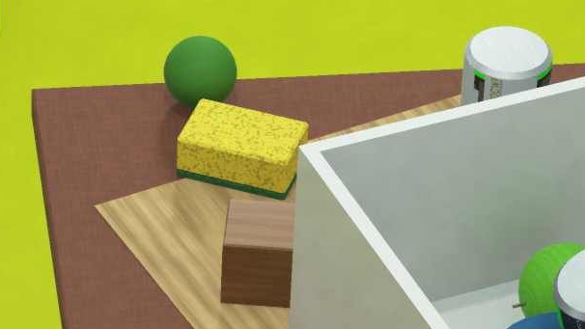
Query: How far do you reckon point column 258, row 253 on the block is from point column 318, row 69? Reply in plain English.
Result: 5.2 ft
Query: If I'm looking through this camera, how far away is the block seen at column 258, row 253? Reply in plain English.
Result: Maybe 10 ft.
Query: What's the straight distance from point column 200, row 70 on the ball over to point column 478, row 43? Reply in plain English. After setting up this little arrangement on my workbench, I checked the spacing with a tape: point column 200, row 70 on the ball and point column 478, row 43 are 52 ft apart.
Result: That 52 ft doesn't fit this picture. I'd estimate 0.7 ft.
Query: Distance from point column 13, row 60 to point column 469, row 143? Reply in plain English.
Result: Somewhere around 5.5 ft.
